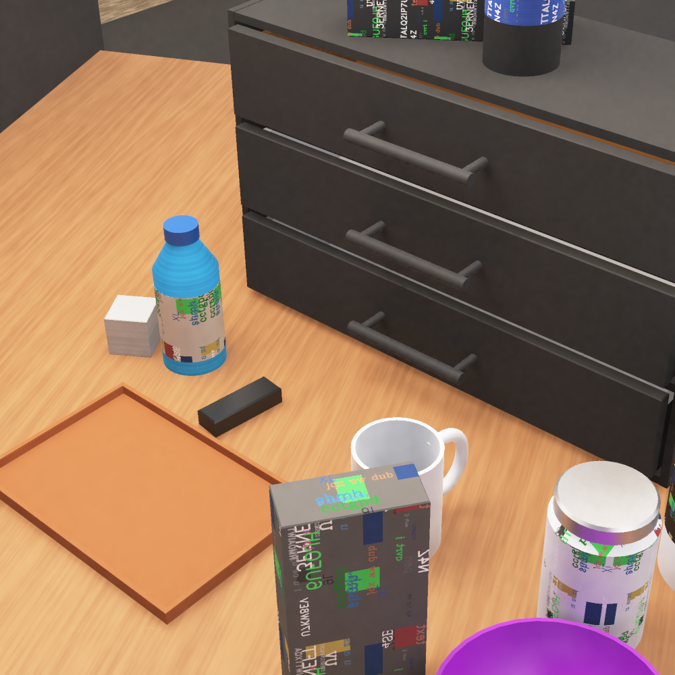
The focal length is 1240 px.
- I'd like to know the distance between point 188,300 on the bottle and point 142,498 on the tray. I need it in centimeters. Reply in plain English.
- Between point 188,300 on the bottle and point 142,498 on the tray, the distance is 18.3 cm.
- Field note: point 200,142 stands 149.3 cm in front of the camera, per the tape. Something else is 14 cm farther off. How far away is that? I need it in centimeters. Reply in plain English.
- That would be 163.3 cm.
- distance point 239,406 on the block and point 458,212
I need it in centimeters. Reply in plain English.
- The distance from point 239,406 on the block to point 458,212 is 24.6 cm.
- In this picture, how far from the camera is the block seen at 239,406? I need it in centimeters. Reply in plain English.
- Seen from the camera, the block seen at 239,406 lies at a depth of 104.7 cm.
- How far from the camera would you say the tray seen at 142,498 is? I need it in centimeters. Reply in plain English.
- In camera coordinates, the tray seen at 142,498 has a depth of 97.8 cm.
